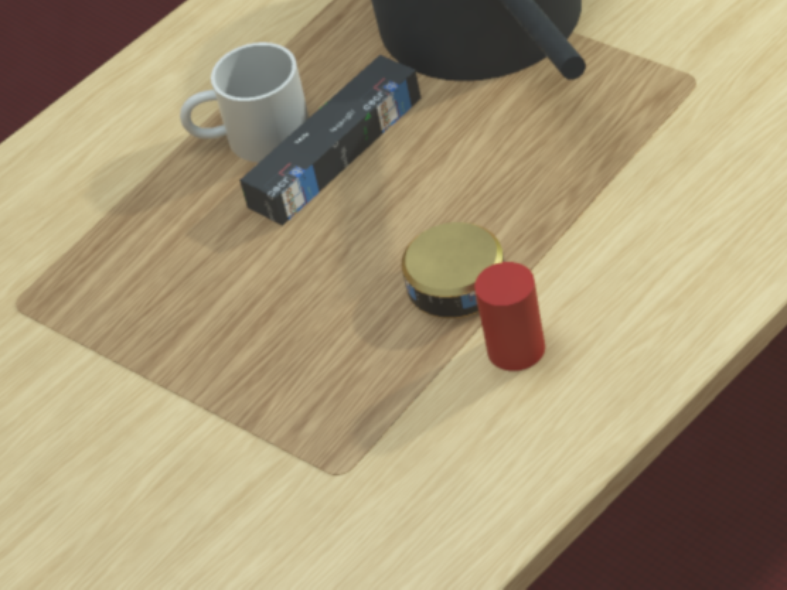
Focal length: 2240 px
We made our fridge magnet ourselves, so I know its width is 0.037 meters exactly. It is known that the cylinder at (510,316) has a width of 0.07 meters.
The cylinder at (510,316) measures 0.07 meters across.
